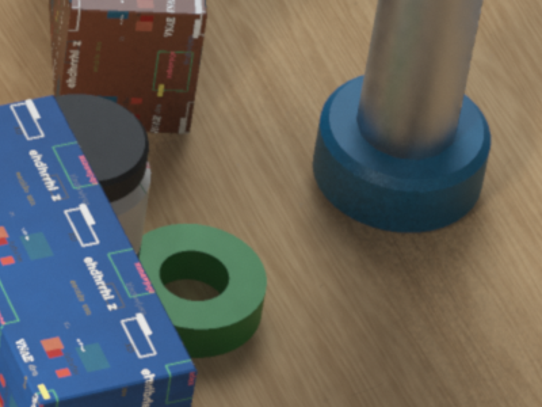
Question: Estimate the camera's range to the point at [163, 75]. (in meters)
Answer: 2.23

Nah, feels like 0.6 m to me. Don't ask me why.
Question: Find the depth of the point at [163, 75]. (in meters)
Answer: 2.23

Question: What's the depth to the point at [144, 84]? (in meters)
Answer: 2.24

